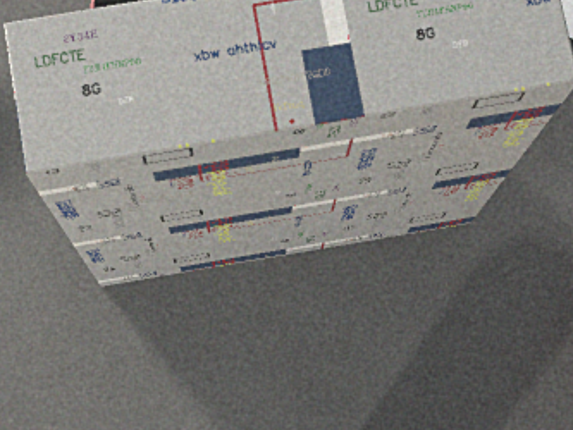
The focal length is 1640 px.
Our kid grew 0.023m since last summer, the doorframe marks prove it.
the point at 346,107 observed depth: 0.601m
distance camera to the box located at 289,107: 0.6m
